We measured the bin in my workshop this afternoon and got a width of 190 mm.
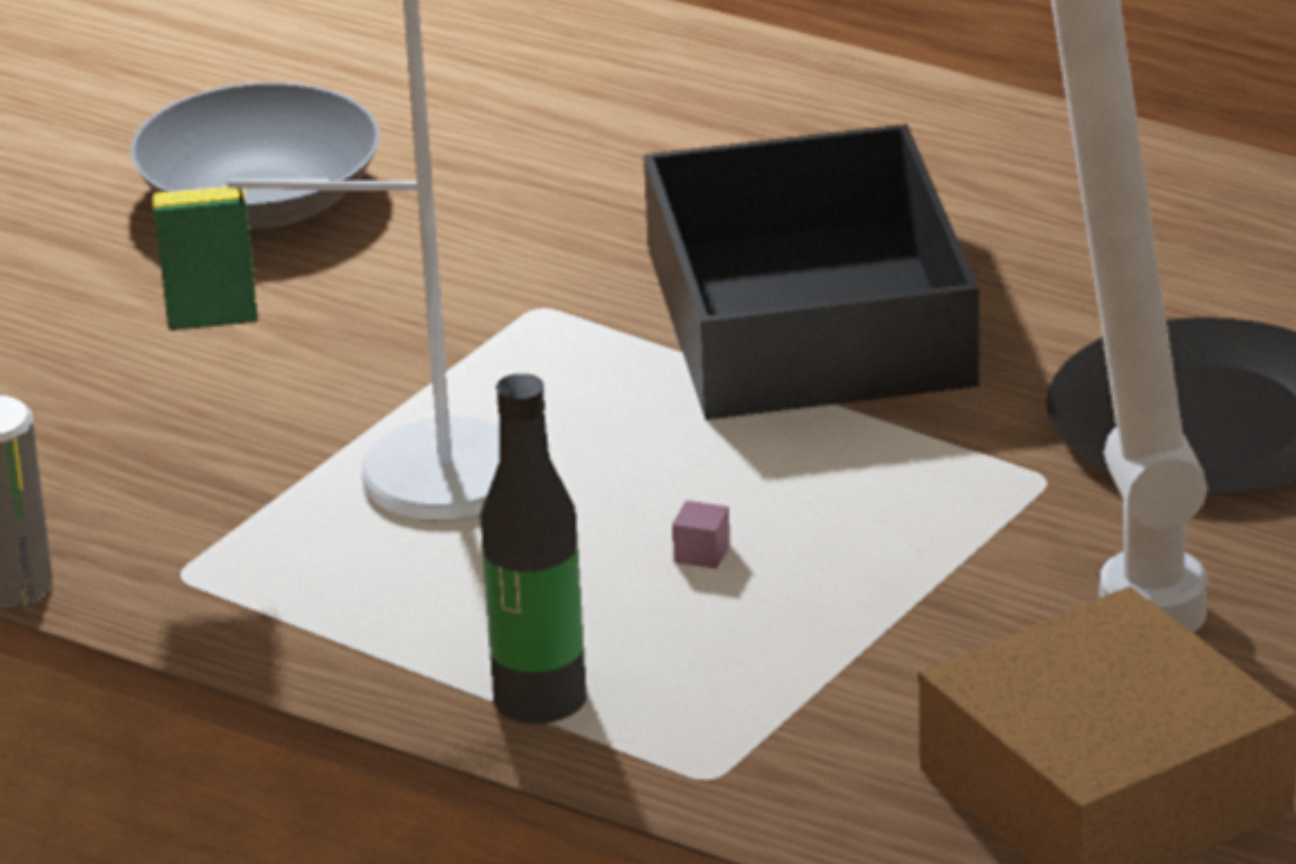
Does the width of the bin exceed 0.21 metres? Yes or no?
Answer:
no
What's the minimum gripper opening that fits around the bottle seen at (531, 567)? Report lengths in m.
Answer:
around 0.05 metres
